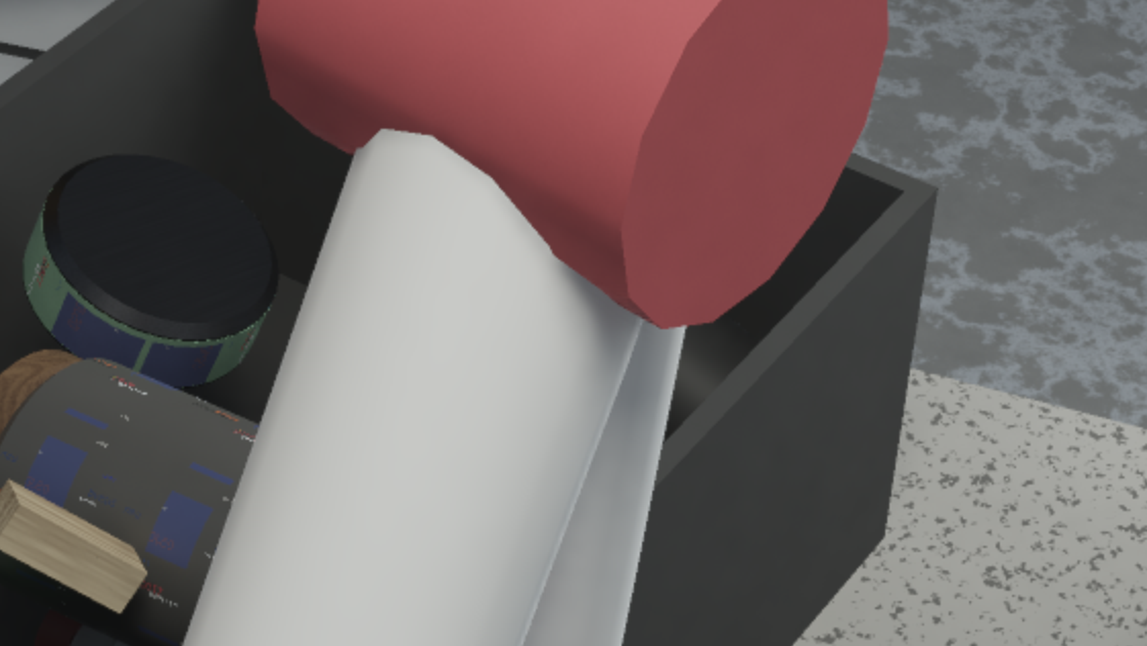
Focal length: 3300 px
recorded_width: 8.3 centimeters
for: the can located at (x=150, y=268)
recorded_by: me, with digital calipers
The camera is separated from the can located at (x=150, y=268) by 113.7 centimeters.
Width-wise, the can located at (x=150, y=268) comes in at 8.3 centimeters.
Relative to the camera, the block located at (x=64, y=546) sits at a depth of 103.7 centimeters.
